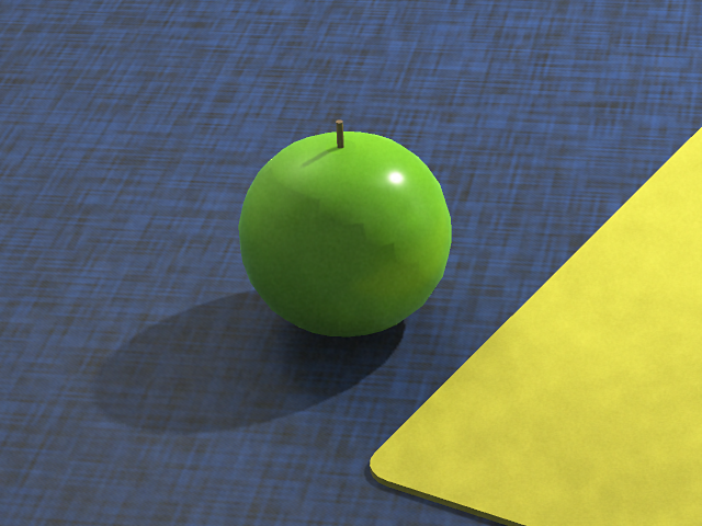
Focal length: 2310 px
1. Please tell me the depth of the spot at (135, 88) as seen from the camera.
I'd say 1035 millimetres.
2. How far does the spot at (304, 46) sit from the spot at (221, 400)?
It comes to 291 millimetres.
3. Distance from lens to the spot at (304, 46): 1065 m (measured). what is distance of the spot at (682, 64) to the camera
Maybe 1032 millimetres.
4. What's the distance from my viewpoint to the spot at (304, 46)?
1065 m can't be right. It looks like about 1065 millimetres.
